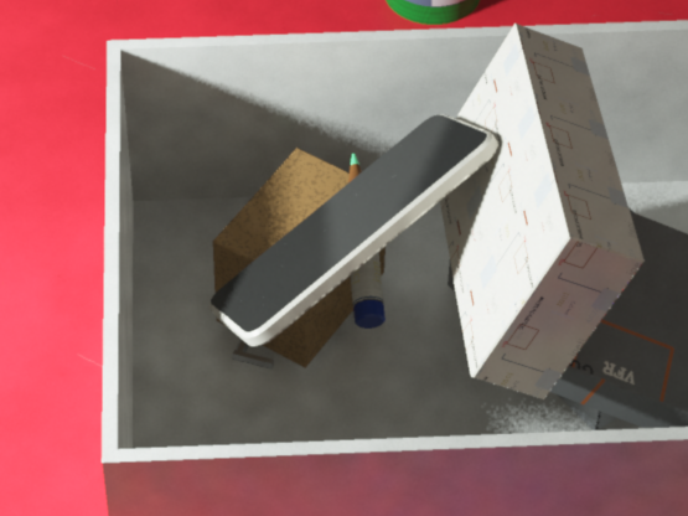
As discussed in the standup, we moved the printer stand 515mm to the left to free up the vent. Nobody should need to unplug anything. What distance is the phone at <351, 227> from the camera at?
~996mm

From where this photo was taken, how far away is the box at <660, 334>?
~984mm

